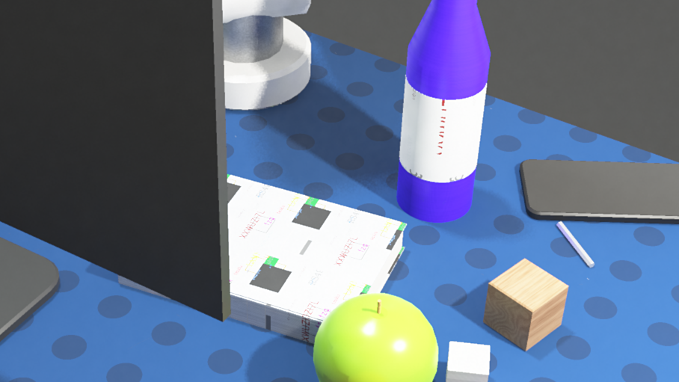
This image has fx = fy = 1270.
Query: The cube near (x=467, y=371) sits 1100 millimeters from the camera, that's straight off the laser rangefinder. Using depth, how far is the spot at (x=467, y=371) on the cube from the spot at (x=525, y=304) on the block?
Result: Straight line: 90 millimeters.
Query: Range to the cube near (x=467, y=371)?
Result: 1100 millimeters.
